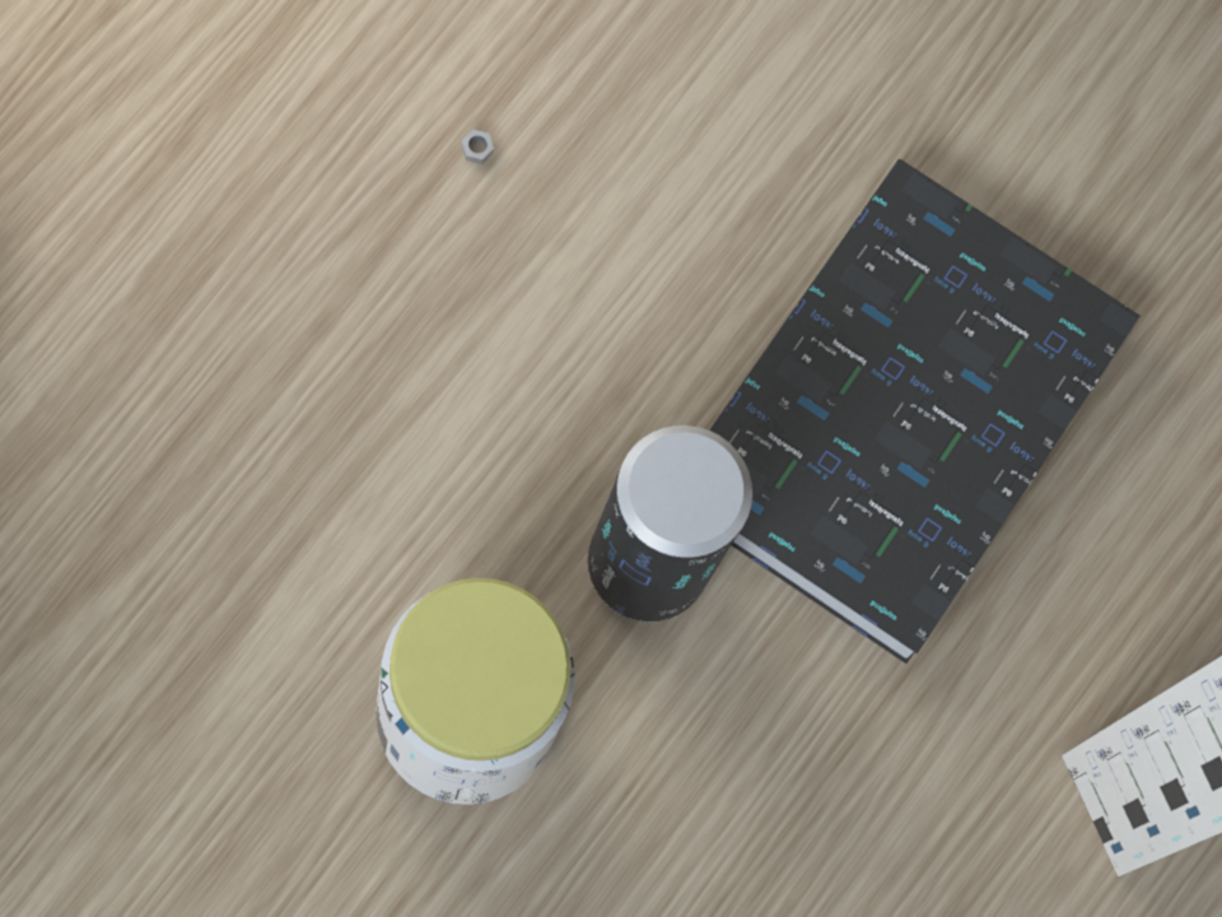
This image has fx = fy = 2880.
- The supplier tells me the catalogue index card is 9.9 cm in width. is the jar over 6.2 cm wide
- yes
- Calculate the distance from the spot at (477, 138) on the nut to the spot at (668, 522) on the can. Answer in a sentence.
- Measured point to point, the spot at (477, 138) on the nut and the spot at (668, 522) on the can are 25.5 cm apart.
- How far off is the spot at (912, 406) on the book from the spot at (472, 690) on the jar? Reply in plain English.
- Straight-line distance, the spot at (472, 690) on the jar to the spot at (912, 406) on the book: 26 cm.
